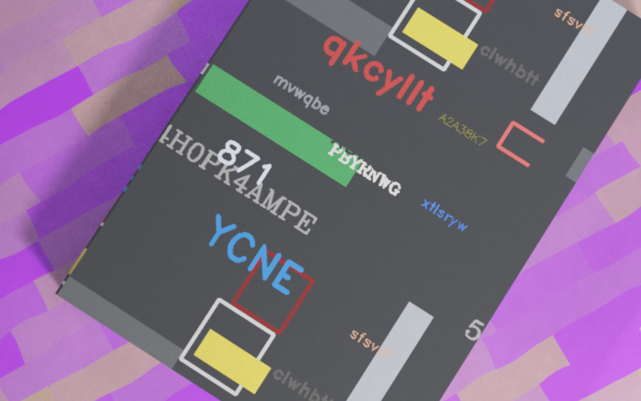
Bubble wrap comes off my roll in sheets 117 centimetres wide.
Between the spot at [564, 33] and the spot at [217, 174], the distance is 12 centimetres.
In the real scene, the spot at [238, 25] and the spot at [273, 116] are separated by 3 centimetres, point to point.
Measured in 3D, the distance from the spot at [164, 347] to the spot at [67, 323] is 4 centimetres.
